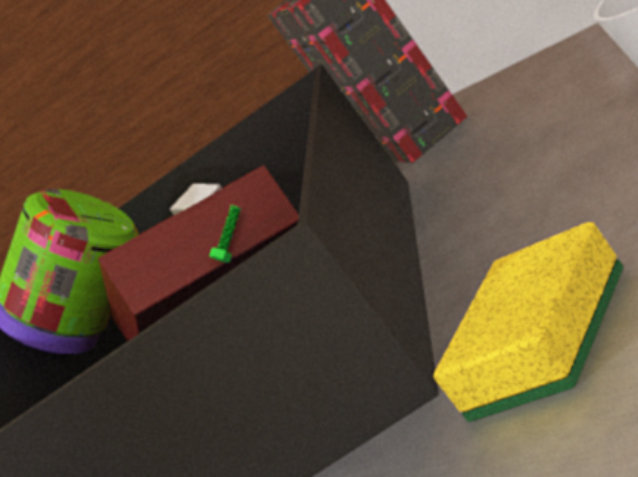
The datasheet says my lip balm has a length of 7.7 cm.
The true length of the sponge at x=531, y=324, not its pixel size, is 11.6 cm.
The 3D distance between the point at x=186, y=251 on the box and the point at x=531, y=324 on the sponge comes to 35.4 cm.
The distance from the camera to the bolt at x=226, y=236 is 92.1 cm.
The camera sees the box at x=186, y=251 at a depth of 92.8 cm.
